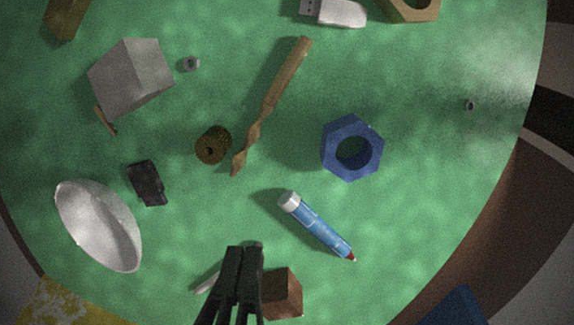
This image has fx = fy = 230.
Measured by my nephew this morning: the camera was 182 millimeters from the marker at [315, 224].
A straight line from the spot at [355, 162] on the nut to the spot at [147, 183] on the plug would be 174 millimeters long.
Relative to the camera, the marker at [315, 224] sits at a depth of 182 millimeters.
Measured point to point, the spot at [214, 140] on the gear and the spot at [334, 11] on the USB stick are 112 millimeters apart.
